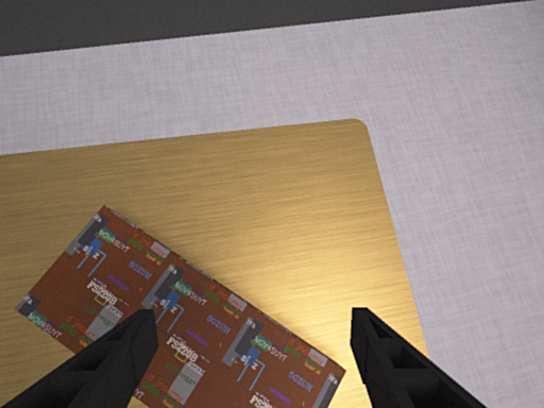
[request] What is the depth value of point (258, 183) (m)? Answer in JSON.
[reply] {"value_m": 0.278}
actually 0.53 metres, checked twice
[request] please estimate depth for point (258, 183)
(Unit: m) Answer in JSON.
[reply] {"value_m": 0.53}
